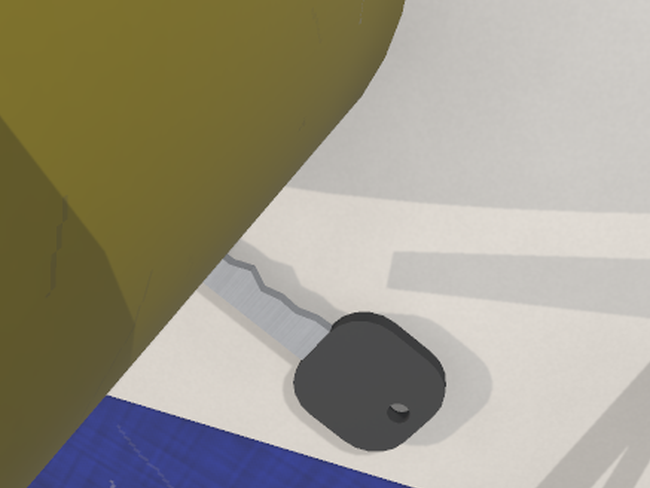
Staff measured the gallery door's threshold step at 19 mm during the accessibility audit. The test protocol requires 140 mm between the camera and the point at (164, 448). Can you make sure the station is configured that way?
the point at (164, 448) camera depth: 146 mm
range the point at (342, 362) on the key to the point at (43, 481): 77 mm
